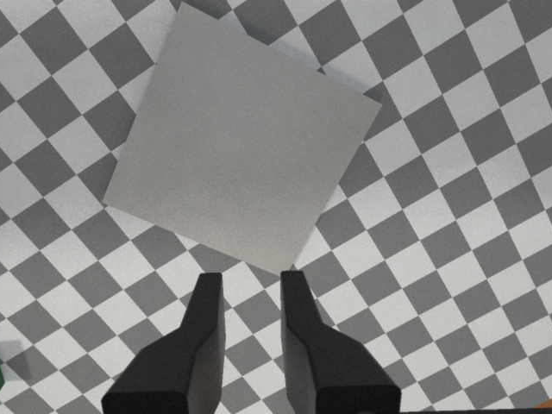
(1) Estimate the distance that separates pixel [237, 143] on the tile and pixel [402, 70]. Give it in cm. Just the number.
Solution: 7.6
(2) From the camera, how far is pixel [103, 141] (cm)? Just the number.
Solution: 20.2
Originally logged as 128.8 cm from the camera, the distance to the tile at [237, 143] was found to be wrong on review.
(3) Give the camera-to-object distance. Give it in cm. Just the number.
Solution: 20.2
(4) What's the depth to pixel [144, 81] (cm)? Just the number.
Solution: 19.5
